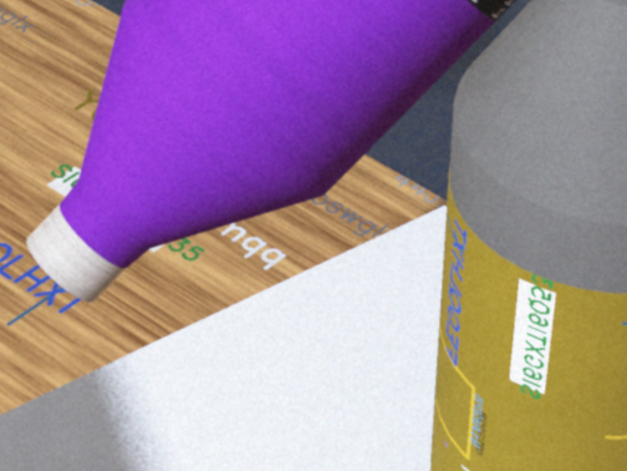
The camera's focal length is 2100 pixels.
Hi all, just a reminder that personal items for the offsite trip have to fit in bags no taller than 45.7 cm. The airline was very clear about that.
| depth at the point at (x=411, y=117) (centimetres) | 219.6 |
